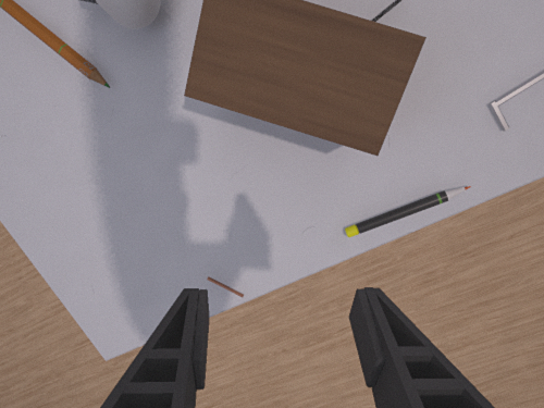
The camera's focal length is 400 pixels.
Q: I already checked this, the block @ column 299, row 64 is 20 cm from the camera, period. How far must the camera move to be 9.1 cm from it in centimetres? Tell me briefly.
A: Going by the figure you gave, it's 10.9 cm.
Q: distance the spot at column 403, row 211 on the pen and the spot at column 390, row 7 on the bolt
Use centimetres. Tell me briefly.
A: Straight line: 13.1 cm.
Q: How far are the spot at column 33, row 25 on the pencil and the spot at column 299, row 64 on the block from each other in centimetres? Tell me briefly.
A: It comes to 20 cm.
